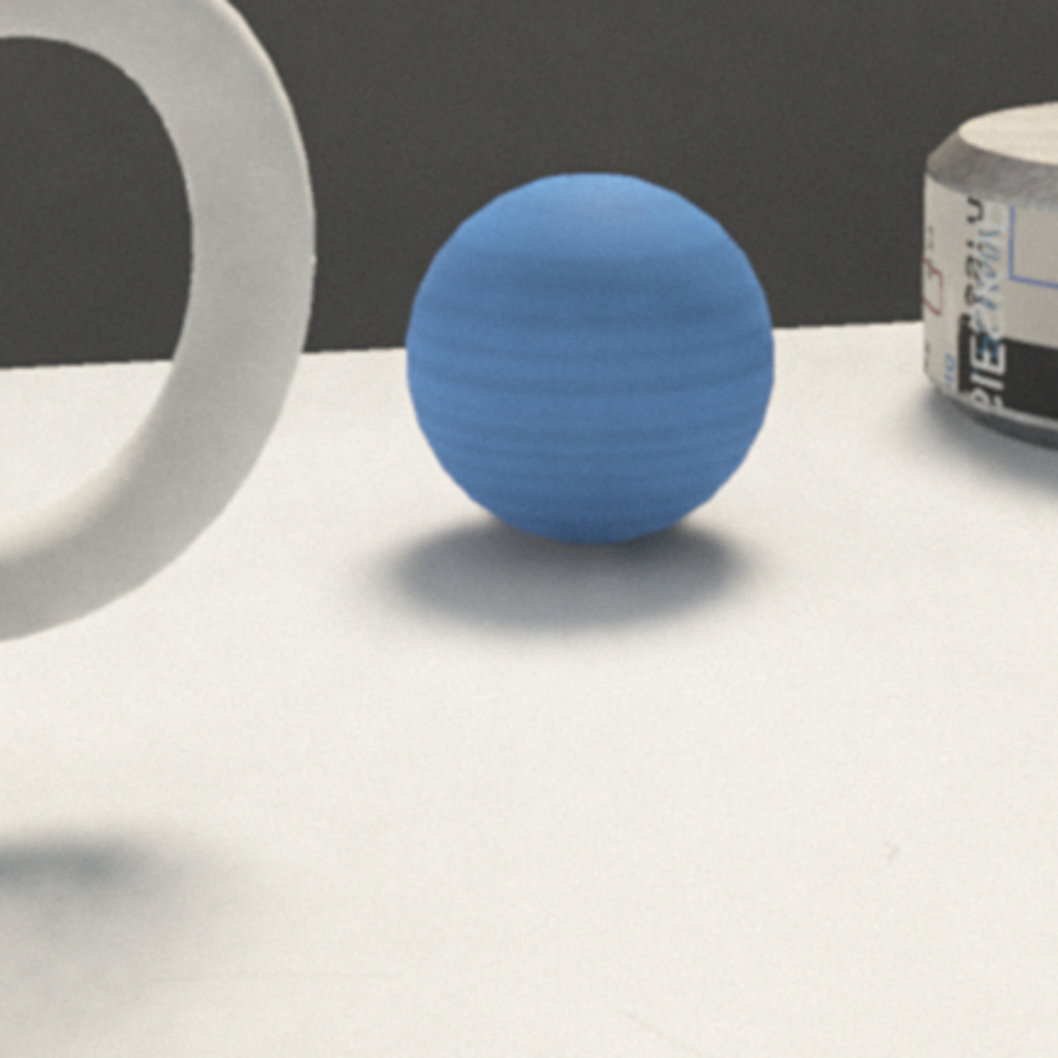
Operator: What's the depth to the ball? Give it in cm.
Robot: 28.4cm
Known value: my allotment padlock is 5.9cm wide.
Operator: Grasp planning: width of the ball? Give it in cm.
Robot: 3.8cm
